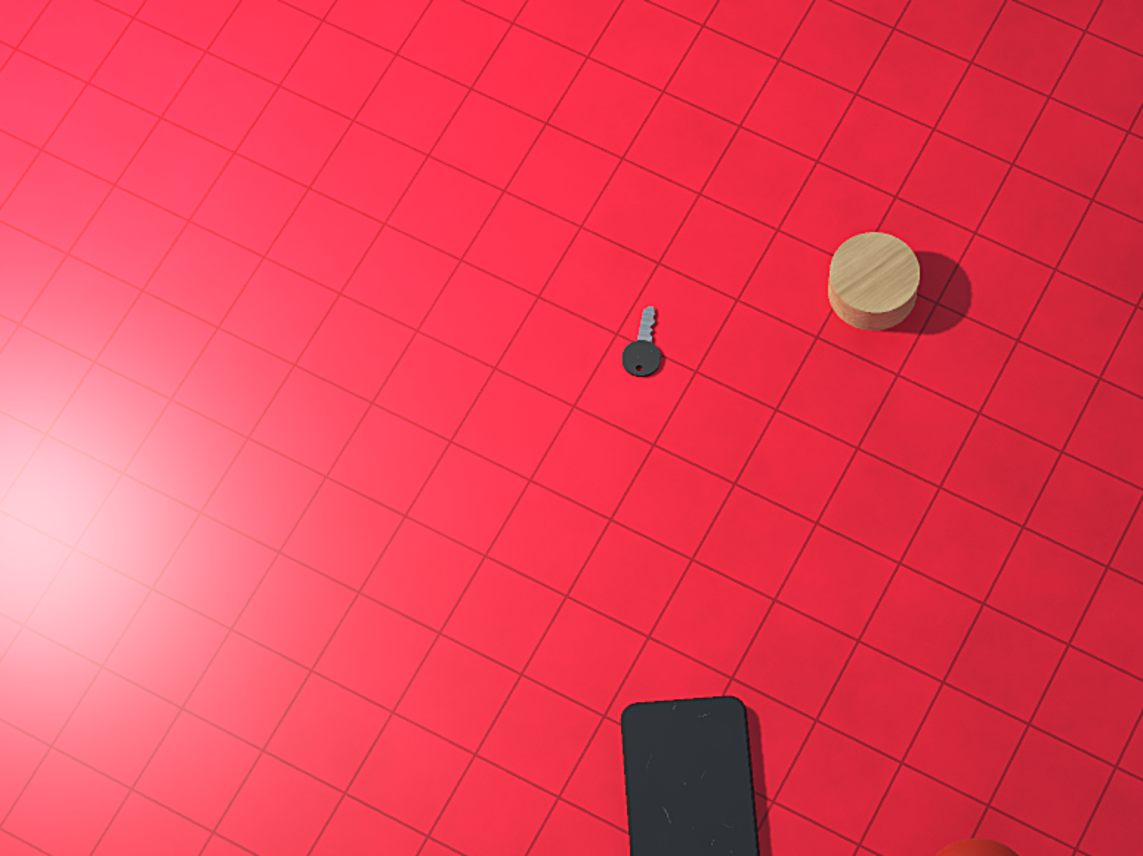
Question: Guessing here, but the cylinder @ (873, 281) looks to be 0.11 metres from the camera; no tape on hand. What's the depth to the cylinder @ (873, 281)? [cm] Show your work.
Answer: Real span: about 5.1 cm
Edges: (830, 274), (916, 288)
Apparent span = sqrt((916 - 830)^2 + (288 - 274)^2) = 87 px
Focal length: about 2630 px
Depth = focal length * real span / apparent span = 2630 * 5.1 / 87 = 154.2 cm
